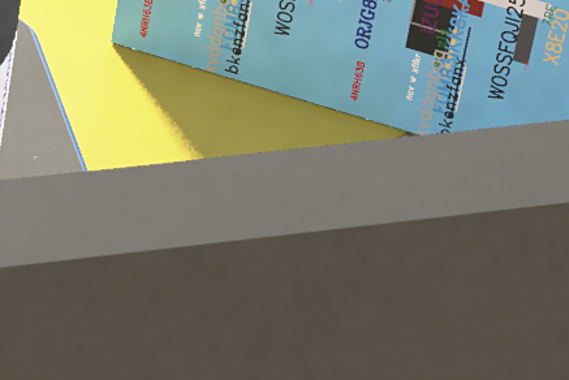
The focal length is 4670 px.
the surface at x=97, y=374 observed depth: 682 millimetres
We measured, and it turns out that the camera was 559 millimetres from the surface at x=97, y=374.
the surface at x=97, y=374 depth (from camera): 559 millimetres
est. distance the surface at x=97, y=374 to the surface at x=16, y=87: 461 millimetres
